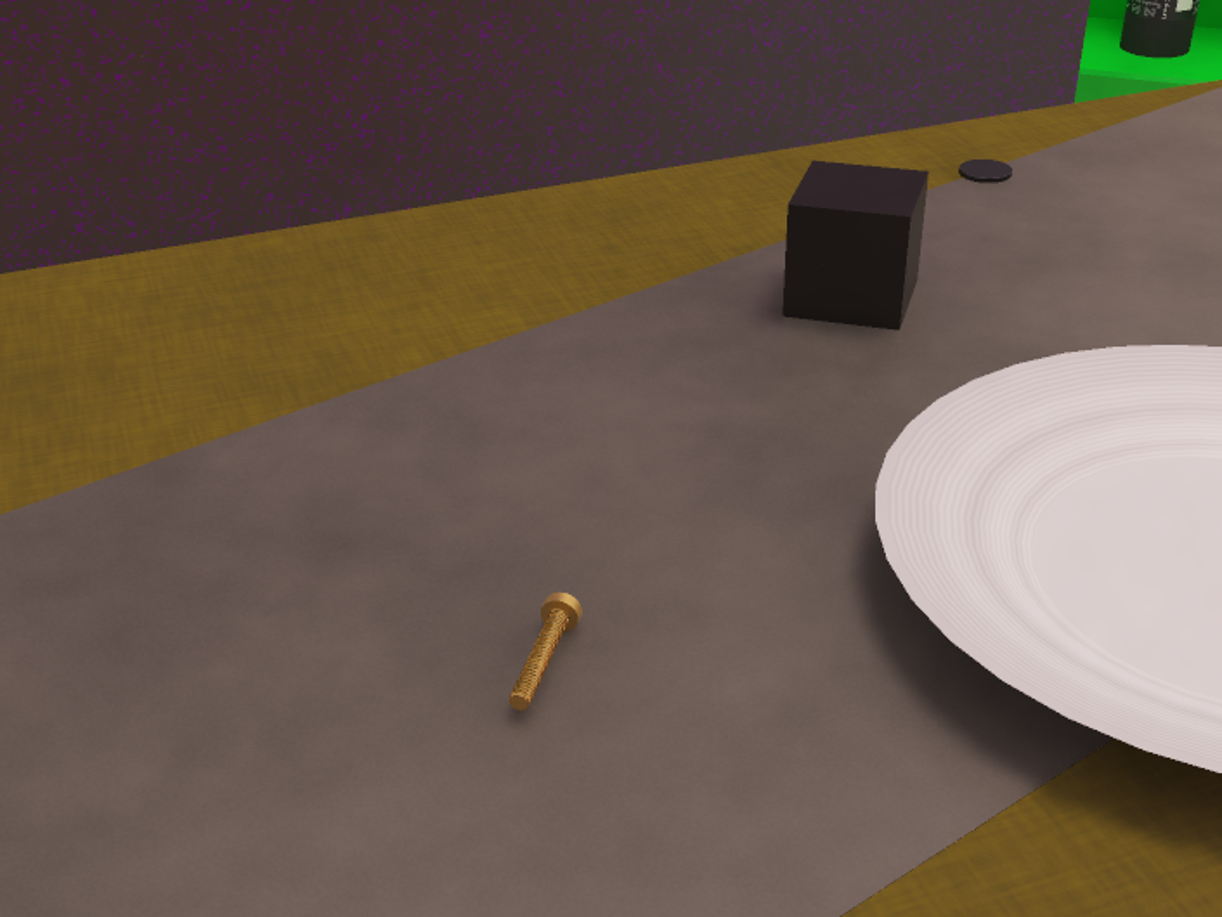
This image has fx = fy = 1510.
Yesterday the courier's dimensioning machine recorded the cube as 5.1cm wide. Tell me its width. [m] 0.051
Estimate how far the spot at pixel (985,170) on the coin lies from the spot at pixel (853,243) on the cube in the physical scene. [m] 0.179
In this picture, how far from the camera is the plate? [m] 0.466
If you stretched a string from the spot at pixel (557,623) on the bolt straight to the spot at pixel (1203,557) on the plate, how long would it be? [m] 0.201
